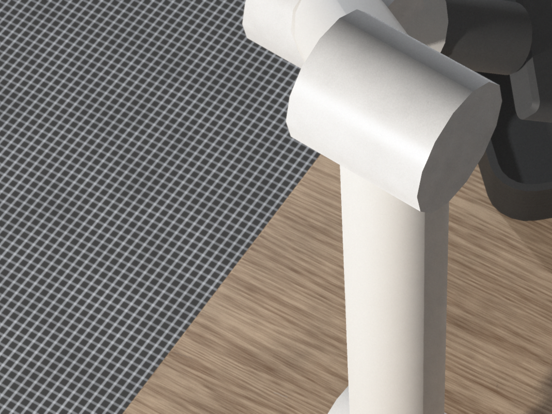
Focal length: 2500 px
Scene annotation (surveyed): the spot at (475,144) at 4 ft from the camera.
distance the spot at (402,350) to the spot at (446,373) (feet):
1
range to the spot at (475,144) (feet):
4
